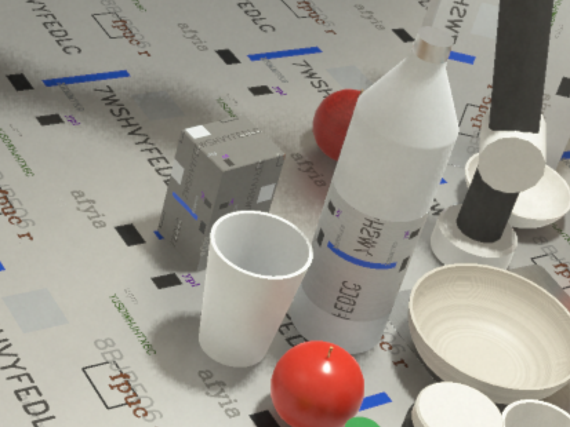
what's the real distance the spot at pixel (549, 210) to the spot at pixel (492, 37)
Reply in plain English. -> The direct distance between the spot at pixel (549, 210) and the spot at pixel (492, 37) works out to 0.197 m.
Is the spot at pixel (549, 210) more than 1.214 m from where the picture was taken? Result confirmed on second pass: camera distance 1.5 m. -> yes
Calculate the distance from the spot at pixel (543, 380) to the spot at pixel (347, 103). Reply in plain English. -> Between the spot at pixel (543, 380) and the spot at pixel (347, 103), the distance is 0.351 m.
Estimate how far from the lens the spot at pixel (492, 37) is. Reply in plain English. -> Seen from the camera, the spot at pixel (492, 37) lies at a depth of 1.449 m.
